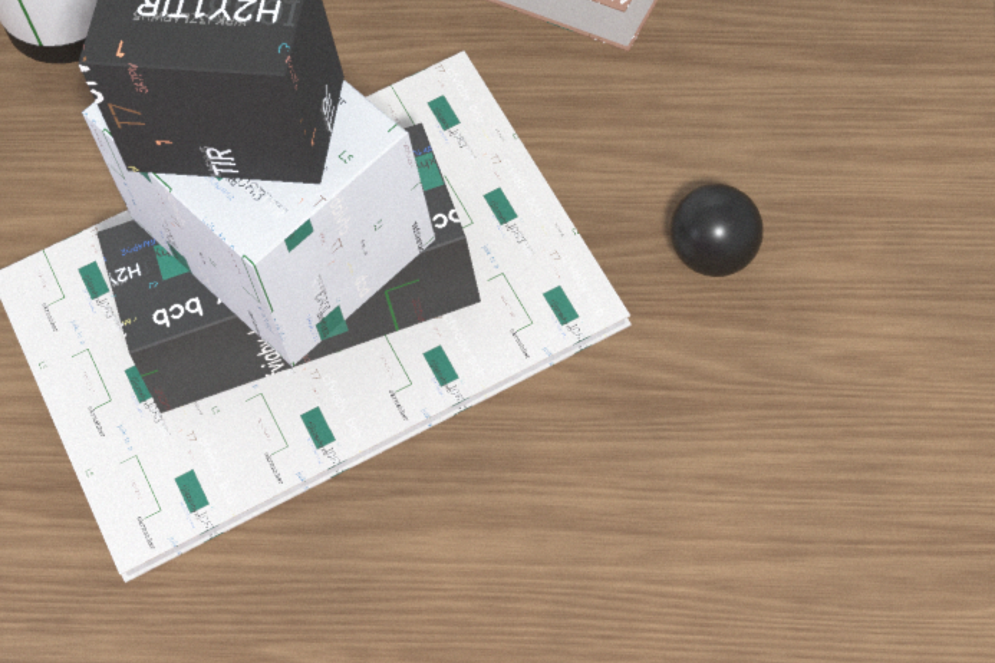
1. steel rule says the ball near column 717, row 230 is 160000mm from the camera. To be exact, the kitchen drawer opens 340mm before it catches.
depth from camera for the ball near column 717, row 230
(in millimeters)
Roughly 918mm. The 160000mm figure must have the wrong number or unit.
